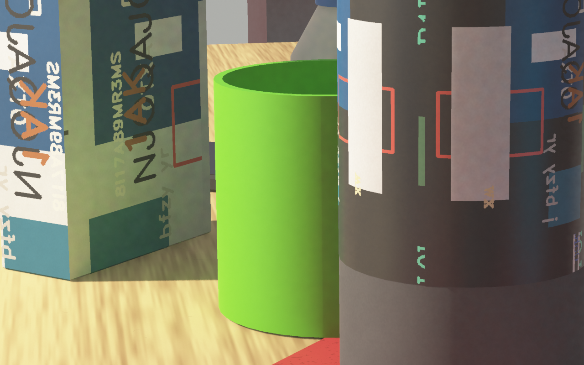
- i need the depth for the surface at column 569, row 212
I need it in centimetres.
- Somewhere near 51.5cm.
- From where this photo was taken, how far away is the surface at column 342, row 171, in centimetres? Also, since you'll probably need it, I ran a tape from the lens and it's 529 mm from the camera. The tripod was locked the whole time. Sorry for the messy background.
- Depth: 52.9cm.
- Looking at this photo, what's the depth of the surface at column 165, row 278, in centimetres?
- 67.3cm from the camera.
